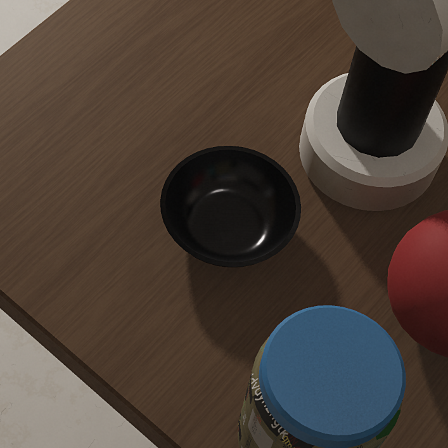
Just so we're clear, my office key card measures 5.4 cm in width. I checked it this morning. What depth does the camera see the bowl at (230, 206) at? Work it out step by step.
Actual size ≈ 8.1 cm
Opposite edges: (160, 206), (300, 206)
Size in the image = 300 - 160 = 140 px
Focal length ≈ 970 px
Distance = focal length × actual size / size in the image = 970 × 8.1 / 140 = 56.1 cm
